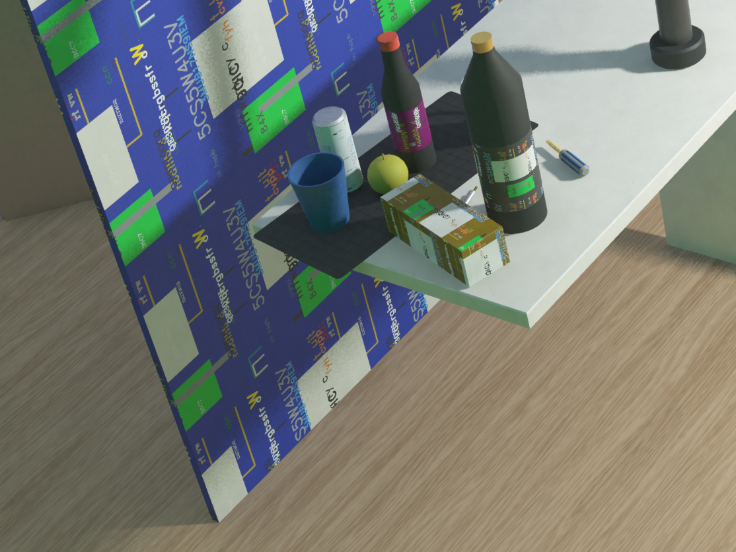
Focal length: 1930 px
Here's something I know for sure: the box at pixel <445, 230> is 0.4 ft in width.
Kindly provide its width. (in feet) 0.4
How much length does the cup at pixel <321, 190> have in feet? 0.5
